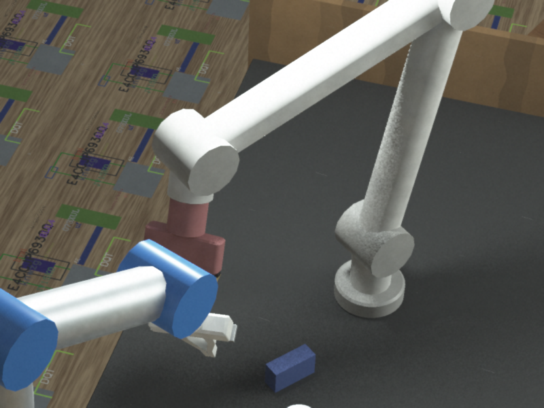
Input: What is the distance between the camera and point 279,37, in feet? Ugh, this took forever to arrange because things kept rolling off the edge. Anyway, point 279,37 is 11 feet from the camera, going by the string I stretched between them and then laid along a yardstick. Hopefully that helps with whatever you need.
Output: 11 feet
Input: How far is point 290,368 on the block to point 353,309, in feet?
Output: Approximately 0.6 feet
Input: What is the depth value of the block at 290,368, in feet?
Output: Approximately 9 feet
